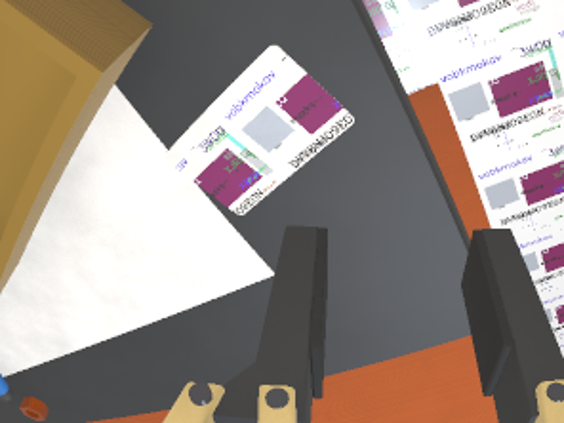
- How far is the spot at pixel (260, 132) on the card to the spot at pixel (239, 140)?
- Approximately 12 millimetres
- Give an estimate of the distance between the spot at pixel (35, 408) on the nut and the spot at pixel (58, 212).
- Approximately 281 millimetres
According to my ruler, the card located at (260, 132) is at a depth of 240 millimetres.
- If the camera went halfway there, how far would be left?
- 120 millimetres
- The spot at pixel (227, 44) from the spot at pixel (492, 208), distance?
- Approximately 1165 millimetres
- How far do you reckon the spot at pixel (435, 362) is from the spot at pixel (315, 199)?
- Approximately 375 millimetres
